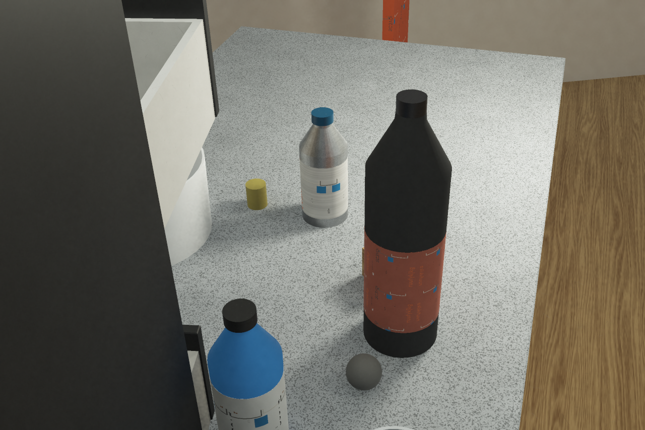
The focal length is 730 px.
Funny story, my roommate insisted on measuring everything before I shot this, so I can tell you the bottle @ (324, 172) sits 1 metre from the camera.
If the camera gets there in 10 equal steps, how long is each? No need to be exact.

0.1 metres

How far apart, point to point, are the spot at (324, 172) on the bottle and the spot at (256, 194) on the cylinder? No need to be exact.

~0.13 metres

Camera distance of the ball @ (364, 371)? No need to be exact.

~0.78 metres

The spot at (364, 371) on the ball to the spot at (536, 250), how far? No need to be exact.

~0.35 metres

